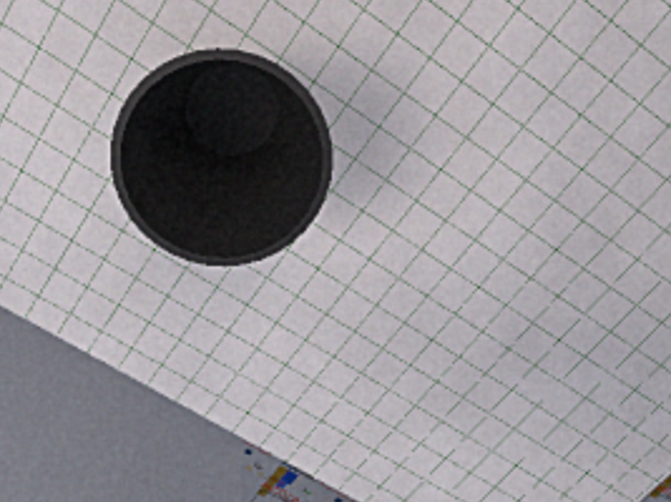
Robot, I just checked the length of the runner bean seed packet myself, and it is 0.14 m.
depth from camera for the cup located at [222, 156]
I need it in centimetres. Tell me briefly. Maybe 28.2 cm.
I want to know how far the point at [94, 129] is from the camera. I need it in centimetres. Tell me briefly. 27.7 cm or so.
